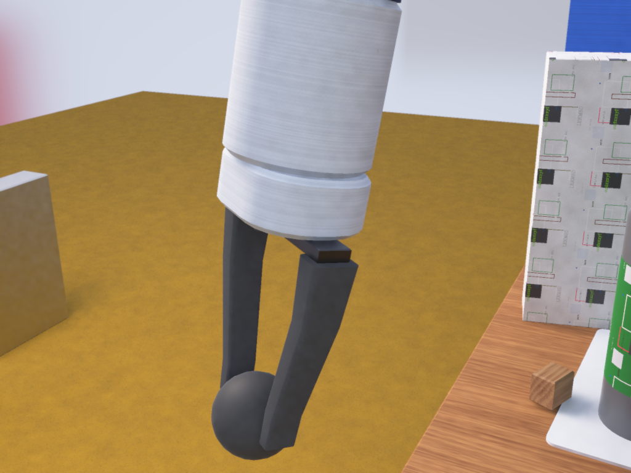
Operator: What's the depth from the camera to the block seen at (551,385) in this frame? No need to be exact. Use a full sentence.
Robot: The camera sees the block seen at (551,385) at a depth of 64 centimetres.
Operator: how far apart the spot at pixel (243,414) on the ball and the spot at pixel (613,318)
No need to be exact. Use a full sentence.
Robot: The segment joining the spot at pixel (243,414) on the ball and the spot at pixel (613,318) has a length of 39 centimetres.
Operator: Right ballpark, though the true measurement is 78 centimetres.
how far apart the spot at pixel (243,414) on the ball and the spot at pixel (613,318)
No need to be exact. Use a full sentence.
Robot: Measured point to point, the spot at pixel (243,414) on the ball and the spot at pixel (613,318) are 78 centimetres apart.
